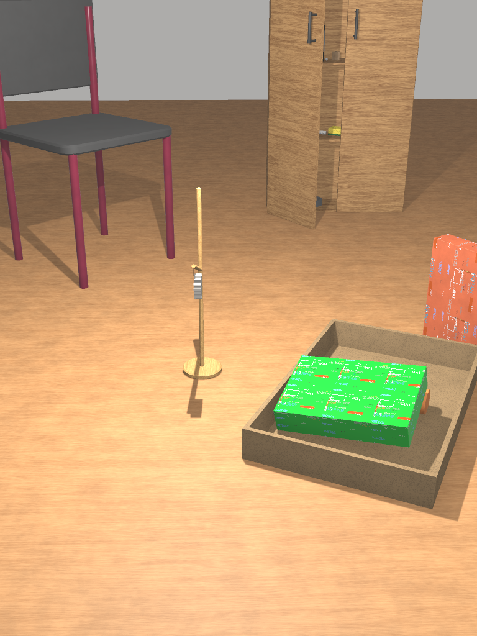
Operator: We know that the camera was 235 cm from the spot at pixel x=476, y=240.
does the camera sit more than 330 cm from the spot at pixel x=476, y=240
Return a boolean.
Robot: false
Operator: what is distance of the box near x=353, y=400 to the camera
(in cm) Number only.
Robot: 134
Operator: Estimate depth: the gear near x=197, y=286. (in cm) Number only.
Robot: 134
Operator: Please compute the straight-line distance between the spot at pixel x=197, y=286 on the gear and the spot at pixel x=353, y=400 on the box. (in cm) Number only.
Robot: 34
